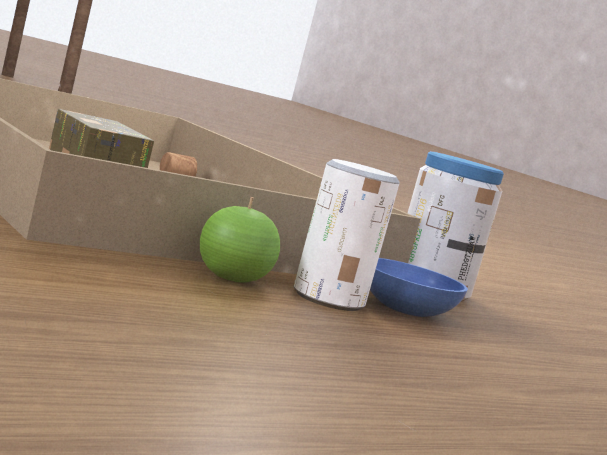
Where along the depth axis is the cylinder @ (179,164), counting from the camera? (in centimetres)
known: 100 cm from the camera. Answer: 100 cm
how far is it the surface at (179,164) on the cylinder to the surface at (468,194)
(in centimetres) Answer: 35.2 cm
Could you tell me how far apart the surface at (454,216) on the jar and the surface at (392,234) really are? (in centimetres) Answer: 4.8 cm
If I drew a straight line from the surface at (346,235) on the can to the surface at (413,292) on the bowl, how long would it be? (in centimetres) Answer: 6.7 cm
